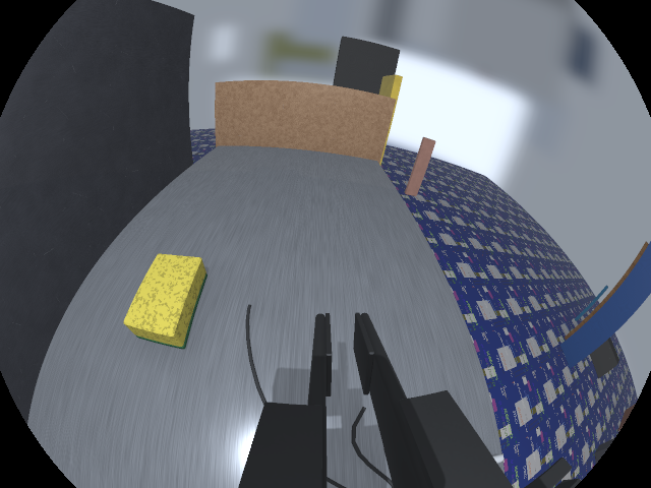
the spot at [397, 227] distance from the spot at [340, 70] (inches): 81.3
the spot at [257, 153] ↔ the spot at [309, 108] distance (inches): 9
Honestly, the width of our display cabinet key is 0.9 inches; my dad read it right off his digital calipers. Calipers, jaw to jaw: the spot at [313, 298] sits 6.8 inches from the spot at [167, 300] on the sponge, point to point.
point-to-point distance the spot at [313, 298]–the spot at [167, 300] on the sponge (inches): 6.8
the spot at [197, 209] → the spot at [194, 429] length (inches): 14.3
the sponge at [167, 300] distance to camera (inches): 7.2
